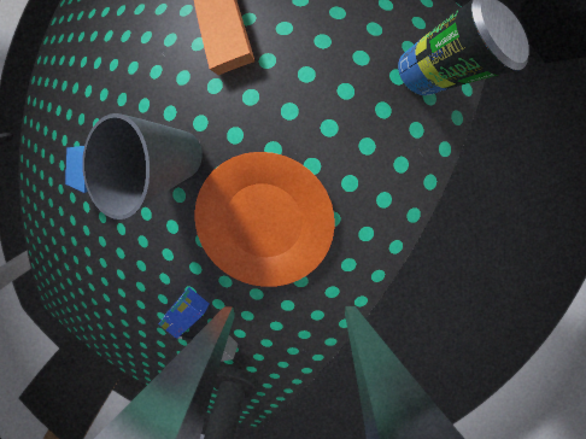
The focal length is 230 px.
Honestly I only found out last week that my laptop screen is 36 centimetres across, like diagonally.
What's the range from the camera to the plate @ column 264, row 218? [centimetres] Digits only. 24
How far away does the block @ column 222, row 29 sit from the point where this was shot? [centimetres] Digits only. 16
